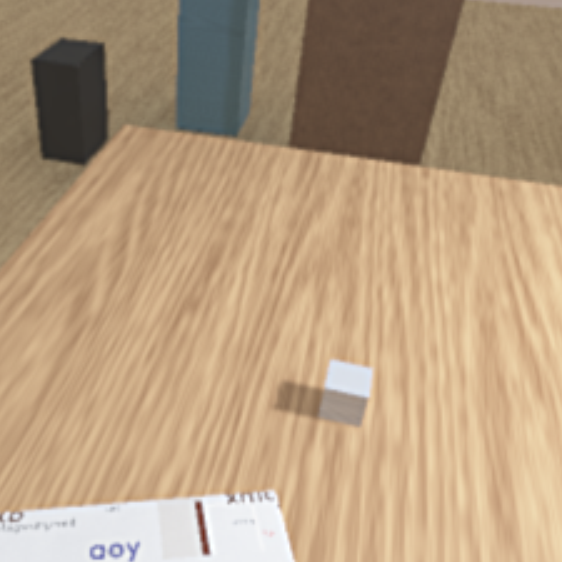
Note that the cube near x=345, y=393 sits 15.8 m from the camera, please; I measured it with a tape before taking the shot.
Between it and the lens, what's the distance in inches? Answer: That 15.8 m doesn't fit this picture. I'd estimate 15.8 inches.
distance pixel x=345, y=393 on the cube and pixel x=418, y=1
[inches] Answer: roughly 53 inches
